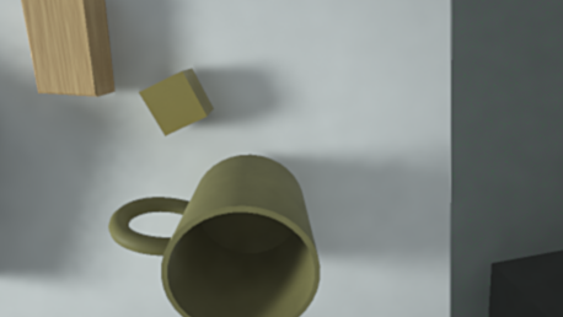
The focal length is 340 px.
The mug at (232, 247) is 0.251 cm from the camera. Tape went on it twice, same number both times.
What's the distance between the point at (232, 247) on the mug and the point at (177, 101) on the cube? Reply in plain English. 0.114 metres
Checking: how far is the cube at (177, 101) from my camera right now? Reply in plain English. It's roughly 0.196 metres from the lens.
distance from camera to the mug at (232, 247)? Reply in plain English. Roughly 0.251 metres. The 0.251 cm figure must have the wrong number or unit.
